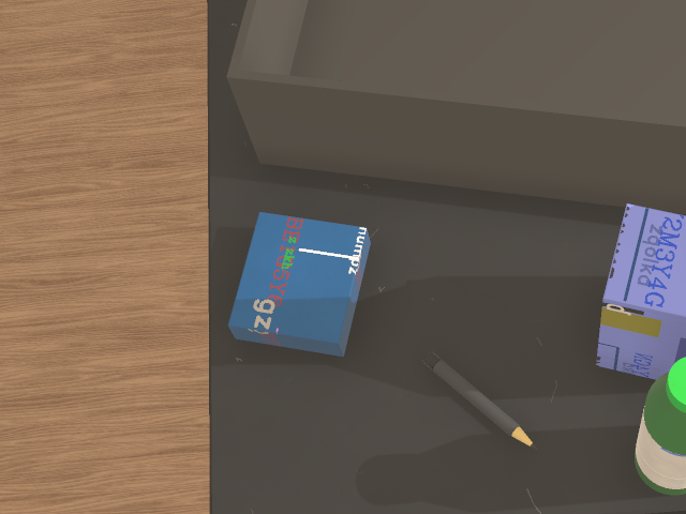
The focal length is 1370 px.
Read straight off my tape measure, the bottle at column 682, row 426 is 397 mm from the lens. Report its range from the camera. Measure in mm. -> 397
